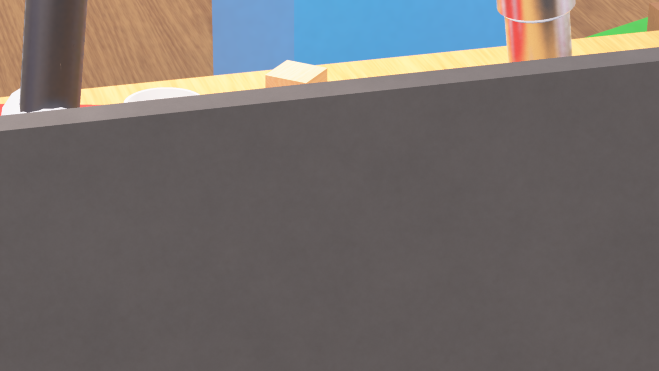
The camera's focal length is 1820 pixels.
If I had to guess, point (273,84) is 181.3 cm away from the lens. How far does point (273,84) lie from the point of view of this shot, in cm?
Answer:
190.1 cm
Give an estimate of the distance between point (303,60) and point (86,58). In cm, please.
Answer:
114.2 cm
